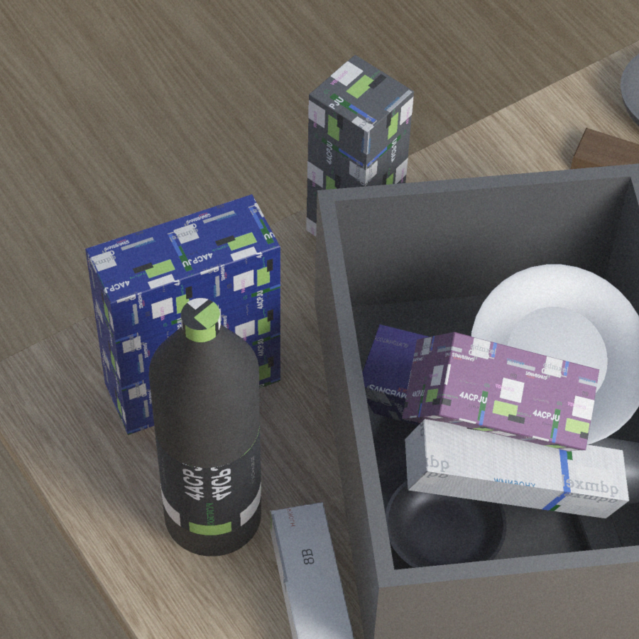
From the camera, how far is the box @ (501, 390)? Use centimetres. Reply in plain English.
Maybe 144 cm.
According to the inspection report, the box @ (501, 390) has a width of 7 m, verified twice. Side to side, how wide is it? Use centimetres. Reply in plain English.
It looks closer to 7 cm, so I'd double-check that 7 m.
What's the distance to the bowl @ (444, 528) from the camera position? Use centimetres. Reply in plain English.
It's roughly 160 cm from the lens.
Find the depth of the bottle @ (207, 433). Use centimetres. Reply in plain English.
About 142 cm from the camera.
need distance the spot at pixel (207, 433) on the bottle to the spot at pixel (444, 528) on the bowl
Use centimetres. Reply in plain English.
~29 cm
